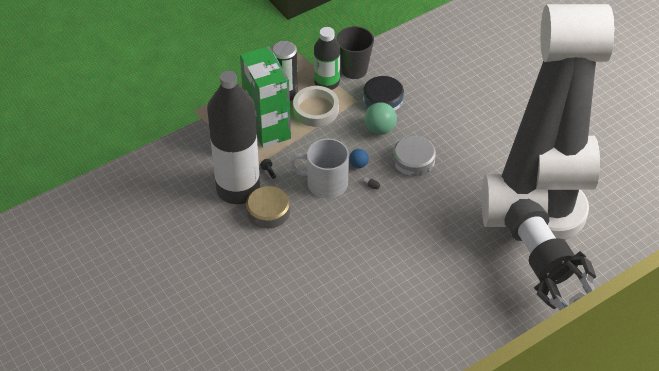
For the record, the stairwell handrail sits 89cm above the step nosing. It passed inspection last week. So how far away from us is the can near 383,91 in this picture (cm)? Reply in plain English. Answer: Along the camera's viewing axis, the can near 383,91 is 246cm out.
